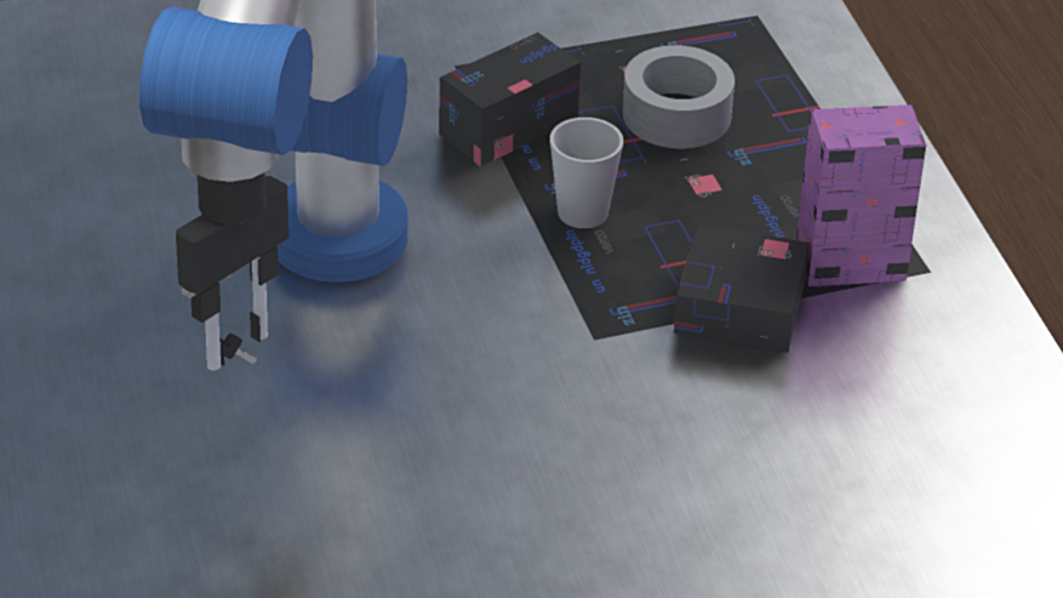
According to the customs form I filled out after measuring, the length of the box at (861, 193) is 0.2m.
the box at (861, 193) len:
0.2m
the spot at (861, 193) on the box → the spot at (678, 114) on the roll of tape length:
0.3m
